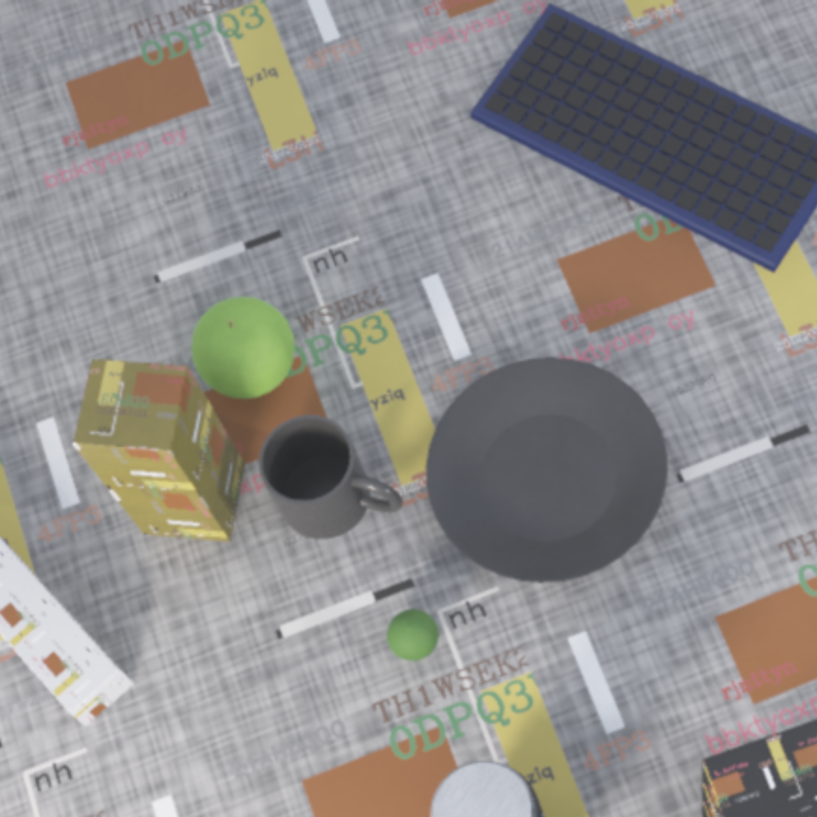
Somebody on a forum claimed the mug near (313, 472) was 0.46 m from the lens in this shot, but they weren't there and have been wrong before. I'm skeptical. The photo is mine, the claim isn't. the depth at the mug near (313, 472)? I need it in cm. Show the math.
Actual size ≈ 10.0 cm
Opposite edges: (275, 429), (356, 524)
Apparent size = sqrt((356 - 275)^2 + (524 - 429)^2) = 125 px
Focal length ≈ 1910 px
Distance = focal length * actual size / apparent size = 1910 * 10.0 / 125 = 152.8 cm
